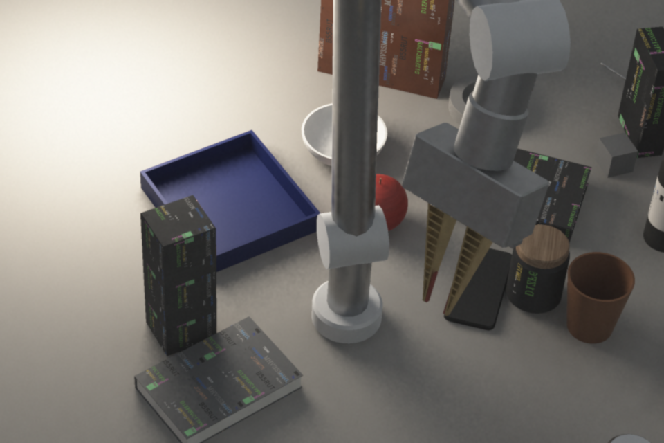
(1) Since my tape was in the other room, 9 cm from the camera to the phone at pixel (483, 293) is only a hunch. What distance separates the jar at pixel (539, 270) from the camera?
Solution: 224 cm
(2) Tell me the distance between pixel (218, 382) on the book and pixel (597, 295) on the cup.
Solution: 53 cm
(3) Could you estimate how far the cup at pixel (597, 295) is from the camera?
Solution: 229 cm
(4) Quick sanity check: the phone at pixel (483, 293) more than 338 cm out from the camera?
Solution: No
